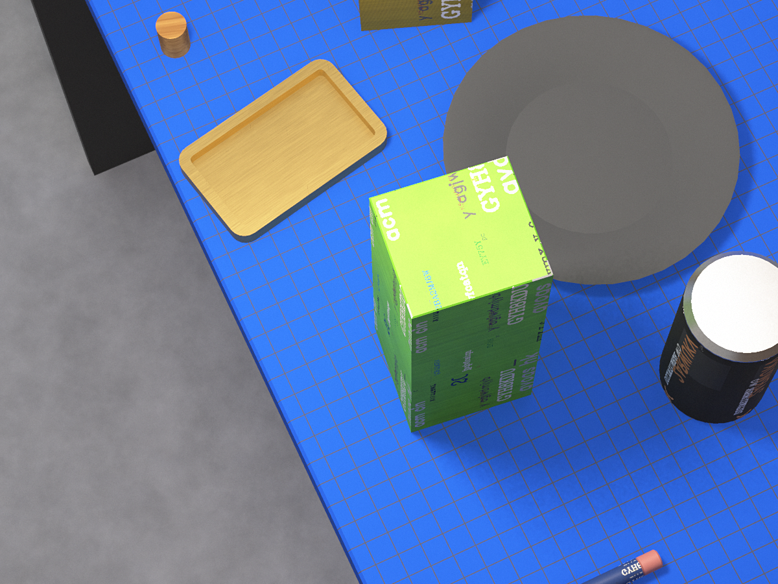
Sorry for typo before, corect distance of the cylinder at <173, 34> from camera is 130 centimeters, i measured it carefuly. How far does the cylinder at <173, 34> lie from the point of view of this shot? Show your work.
Depth = 130.0 cm (as stated)
Answer: 130.0 cm
